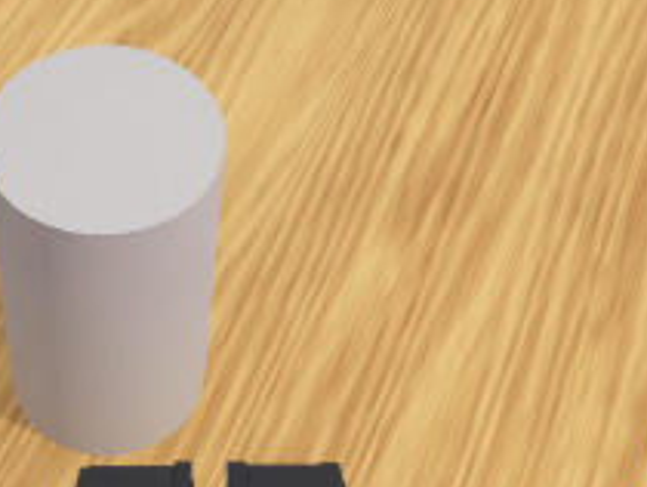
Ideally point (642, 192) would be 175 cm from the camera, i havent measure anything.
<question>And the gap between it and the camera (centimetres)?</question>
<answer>29.1 centimetres.</answer>
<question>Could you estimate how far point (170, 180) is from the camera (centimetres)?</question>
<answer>19.2 centimetres.</answer>
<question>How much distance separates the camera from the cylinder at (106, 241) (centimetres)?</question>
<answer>18.6 centimetres.</answer>
